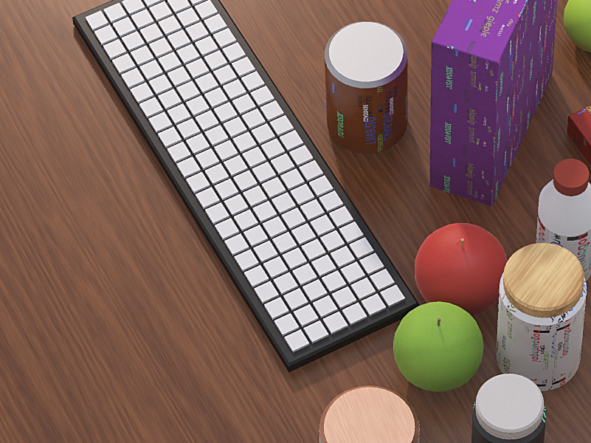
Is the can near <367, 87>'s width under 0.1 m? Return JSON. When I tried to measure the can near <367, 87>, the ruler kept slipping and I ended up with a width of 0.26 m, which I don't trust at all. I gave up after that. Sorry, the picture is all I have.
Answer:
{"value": true}
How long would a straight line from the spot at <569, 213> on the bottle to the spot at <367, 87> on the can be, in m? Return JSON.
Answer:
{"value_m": 0.22}
